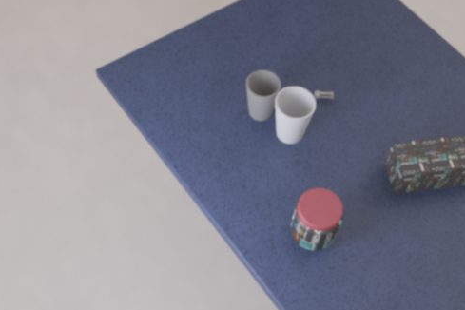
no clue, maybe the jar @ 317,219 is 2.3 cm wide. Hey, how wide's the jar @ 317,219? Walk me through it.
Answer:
Depth ≈ 105.0 cm
Edges: (295, 212), (339, 226)
Size in the image = √((339 − 295)² + (226 − 212)²) = 46 px
Focal length ≈ 600 px
Physical size = depth × size in the image ÷ focal length = 105.0 × 46 ÷ 600 = 8.1 cm
